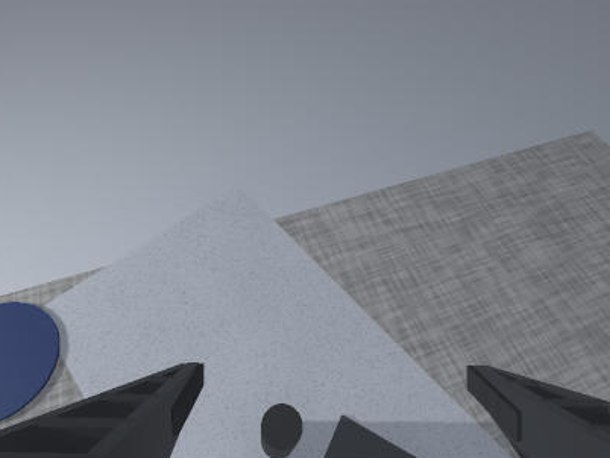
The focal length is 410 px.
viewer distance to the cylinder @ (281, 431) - 26.2 cm.
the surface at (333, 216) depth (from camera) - 44.1 cm.
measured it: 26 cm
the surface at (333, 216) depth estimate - 26 cm.
